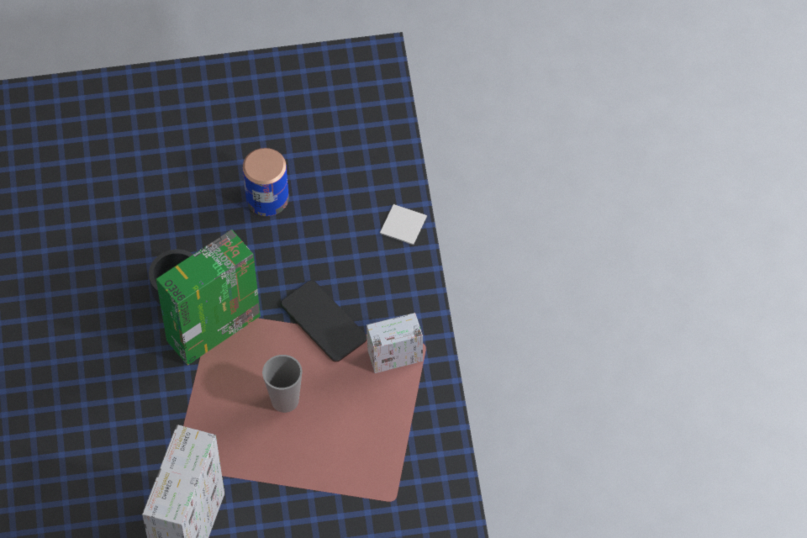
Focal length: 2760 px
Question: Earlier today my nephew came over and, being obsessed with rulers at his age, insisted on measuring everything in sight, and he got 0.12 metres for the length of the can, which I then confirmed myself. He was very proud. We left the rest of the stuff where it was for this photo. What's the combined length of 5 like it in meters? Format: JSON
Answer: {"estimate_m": 0.6}

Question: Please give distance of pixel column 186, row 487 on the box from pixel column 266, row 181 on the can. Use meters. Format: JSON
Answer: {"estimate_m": 0.63}

